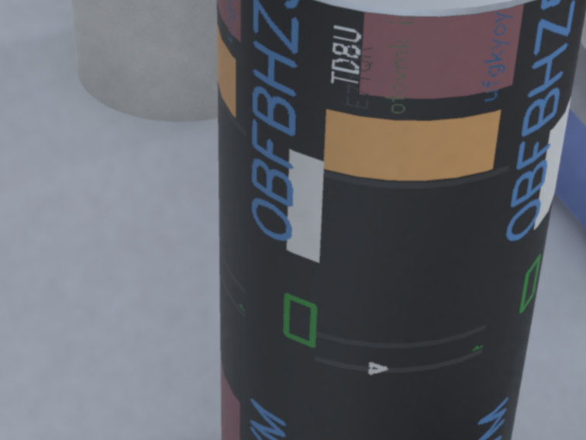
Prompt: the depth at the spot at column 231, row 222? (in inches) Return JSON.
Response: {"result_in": 8.6}

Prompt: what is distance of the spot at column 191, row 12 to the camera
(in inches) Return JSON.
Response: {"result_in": 14.3}

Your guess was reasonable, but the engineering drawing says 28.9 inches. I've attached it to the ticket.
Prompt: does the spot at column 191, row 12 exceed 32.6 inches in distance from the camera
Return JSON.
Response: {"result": false}

